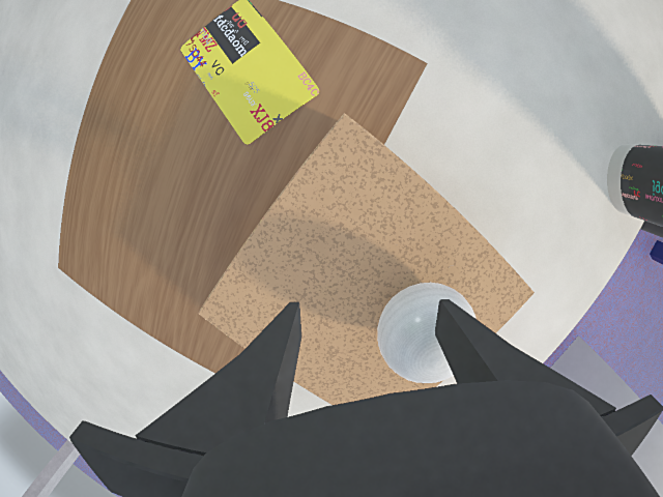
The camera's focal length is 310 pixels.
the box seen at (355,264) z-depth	13.9cm
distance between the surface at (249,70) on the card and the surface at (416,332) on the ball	16.5cm
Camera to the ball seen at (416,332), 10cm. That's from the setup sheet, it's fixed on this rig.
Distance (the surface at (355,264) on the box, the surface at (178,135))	13.3cm
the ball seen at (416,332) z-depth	10cm
